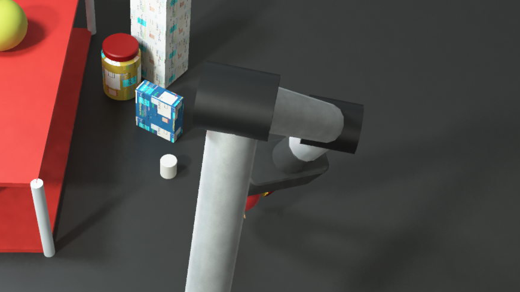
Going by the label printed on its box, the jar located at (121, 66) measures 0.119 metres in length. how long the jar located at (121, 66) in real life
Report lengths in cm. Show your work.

True span ≈ 11.9 cm (from the question)
Answer: 11.9 cm
